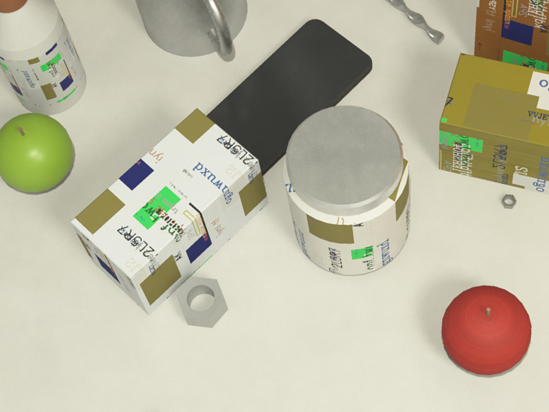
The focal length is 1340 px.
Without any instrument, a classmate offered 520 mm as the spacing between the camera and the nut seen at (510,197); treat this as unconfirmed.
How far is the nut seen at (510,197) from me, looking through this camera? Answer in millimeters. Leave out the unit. 1005
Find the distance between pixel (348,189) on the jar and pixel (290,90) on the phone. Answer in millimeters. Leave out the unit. 184
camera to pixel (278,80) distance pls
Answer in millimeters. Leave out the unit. 1066
